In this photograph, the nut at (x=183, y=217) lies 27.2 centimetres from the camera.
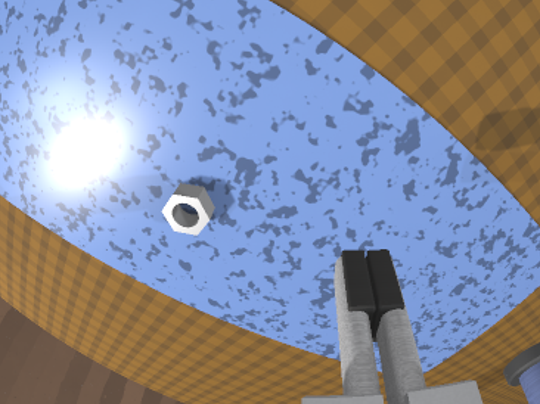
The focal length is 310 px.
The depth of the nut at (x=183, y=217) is 27.2 centimetres.
